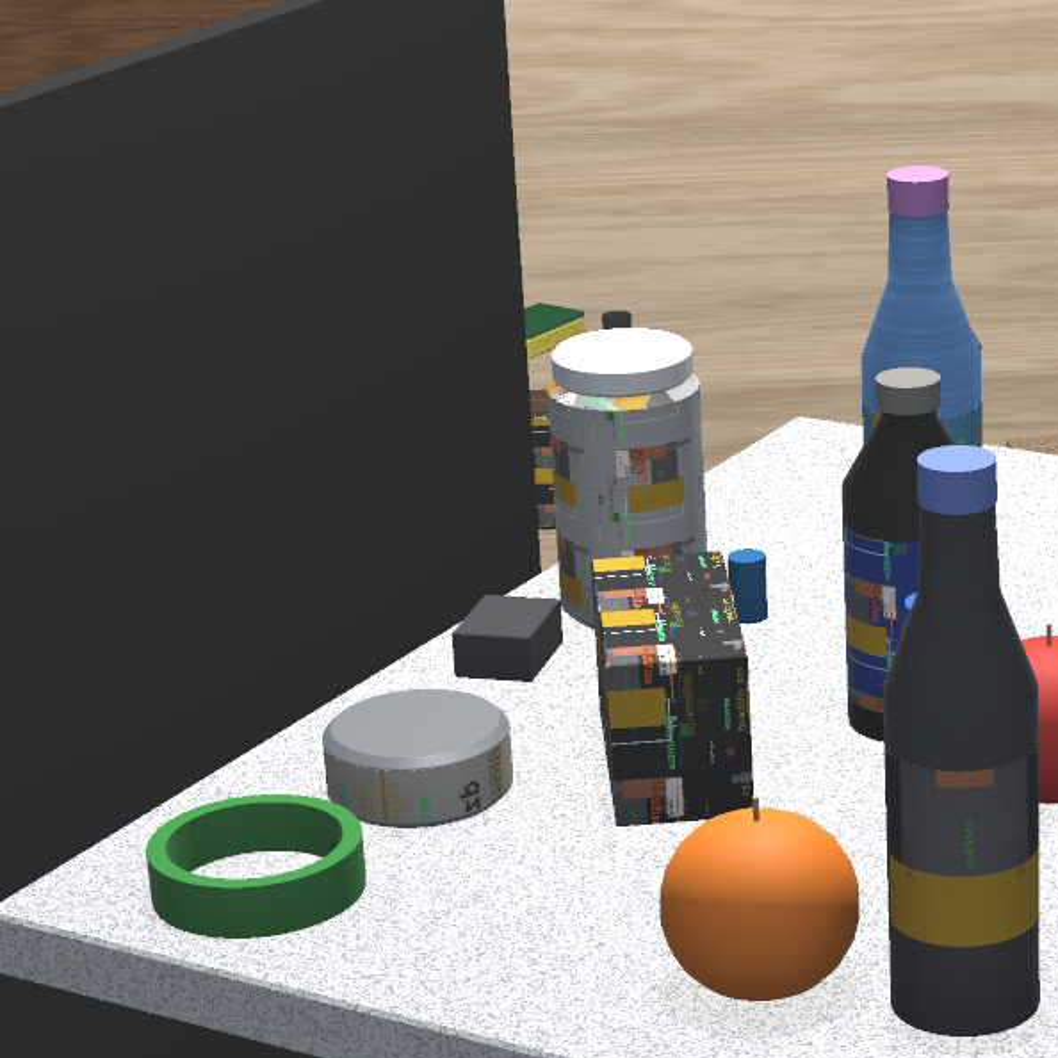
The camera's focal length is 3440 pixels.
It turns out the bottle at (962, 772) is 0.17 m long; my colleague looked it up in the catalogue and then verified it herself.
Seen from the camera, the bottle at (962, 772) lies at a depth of 0.95 m.
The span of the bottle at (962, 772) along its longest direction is 0.17 m.
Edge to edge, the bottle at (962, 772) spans 0.04 m.
